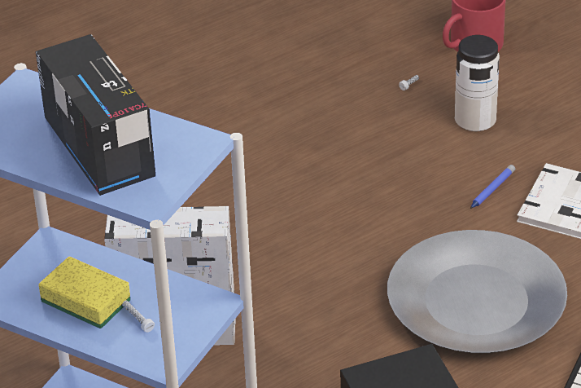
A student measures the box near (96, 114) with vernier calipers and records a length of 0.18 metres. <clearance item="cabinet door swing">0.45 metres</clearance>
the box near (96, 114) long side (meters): 0.18
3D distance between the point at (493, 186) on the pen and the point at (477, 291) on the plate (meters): 0.22
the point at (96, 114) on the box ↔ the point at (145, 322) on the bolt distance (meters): 0.32
